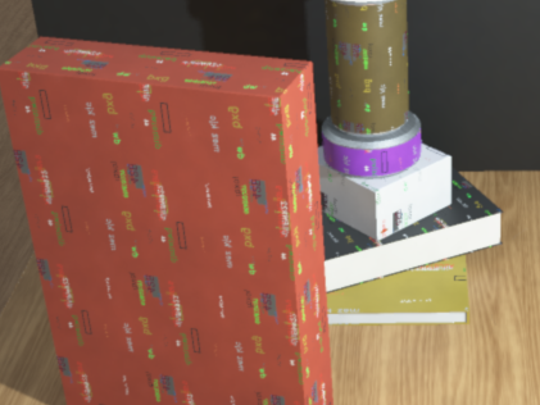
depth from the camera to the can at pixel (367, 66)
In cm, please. approximately 98.5 cm
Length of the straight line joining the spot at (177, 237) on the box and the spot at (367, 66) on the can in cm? approximately 26 cm
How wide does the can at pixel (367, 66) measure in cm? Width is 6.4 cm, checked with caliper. 6.4 cm
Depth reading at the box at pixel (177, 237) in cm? approximately 80.7 cm
